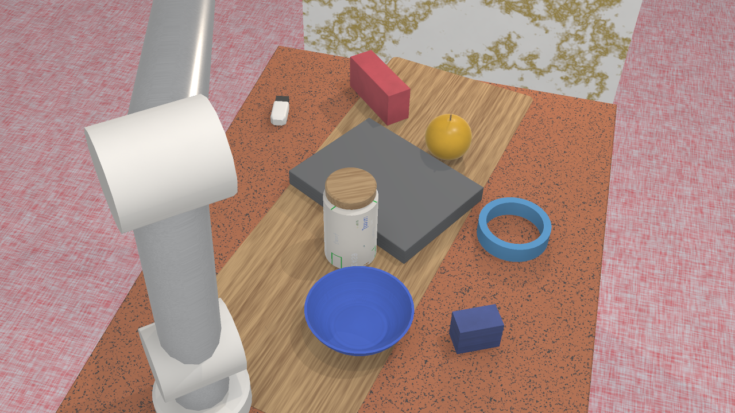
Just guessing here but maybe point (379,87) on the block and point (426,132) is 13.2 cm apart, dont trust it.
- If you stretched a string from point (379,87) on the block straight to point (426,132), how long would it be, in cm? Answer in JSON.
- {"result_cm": 10.9}
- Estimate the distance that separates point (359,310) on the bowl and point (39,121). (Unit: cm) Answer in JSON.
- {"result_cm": 165.7}
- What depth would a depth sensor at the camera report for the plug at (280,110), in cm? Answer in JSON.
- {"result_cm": 126.7}
